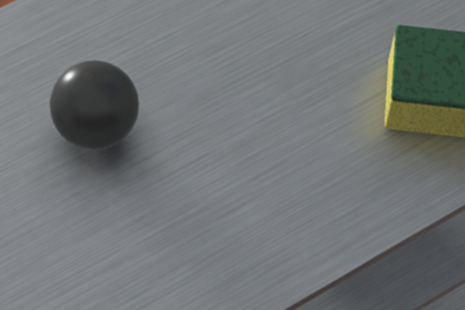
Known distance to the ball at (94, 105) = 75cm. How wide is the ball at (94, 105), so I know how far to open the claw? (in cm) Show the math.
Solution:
Depth ≈ 75.0 cm (as stated)
Opposite edges: (55, 85), (133, 124)
Apparent span = √((133 - 55)² + (124 - 85)²) = 87 px
Focal length ≈ 1520 px
True span = depth × apparent span / focal length = 75.0 × 87 / 1520 = 4.3 cm
